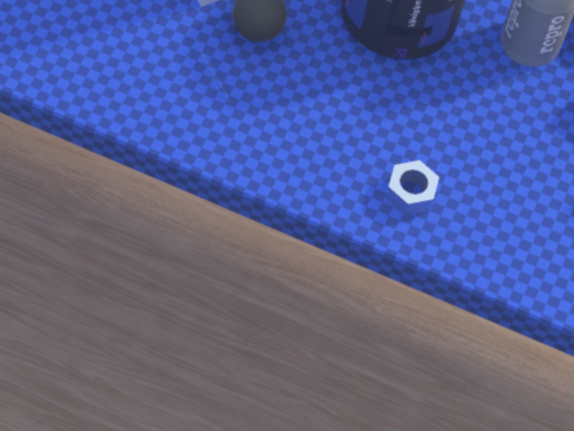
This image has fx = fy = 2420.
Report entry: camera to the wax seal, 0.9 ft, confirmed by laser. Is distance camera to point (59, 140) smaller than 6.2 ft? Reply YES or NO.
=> NO.
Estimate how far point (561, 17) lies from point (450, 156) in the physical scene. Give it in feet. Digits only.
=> 0.4
